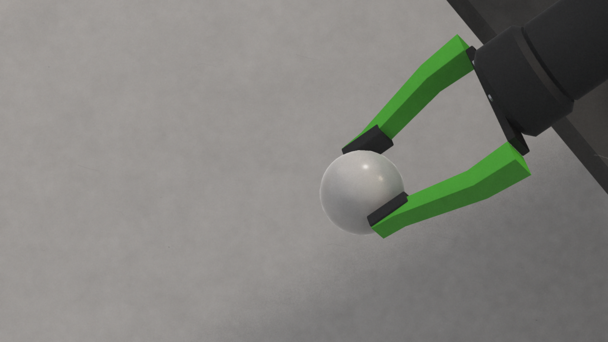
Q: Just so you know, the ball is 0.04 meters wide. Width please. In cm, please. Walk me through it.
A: Real size ≈ 4.0 cm (given)
No estimate is needed, so the answer is 4.0 cm.
